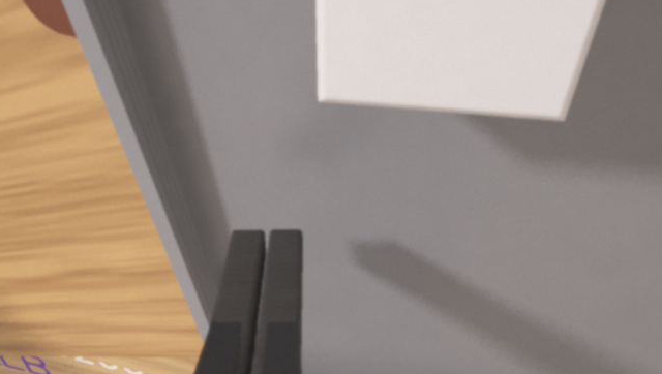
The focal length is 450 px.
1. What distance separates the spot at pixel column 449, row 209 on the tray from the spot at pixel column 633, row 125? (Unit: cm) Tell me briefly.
roughly 4.3 centimeters
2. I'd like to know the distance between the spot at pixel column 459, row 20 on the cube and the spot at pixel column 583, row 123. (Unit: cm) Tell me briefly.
Close to 5.6 centimeters.
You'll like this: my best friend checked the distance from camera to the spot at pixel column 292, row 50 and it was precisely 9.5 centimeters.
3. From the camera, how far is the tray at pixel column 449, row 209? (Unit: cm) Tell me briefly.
11.2 centimeters from the camera.
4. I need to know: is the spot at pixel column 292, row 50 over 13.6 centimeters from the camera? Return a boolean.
False
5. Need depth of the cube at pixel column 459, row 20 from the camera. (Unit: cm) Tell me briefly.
Depth: 5.4 centimeters.
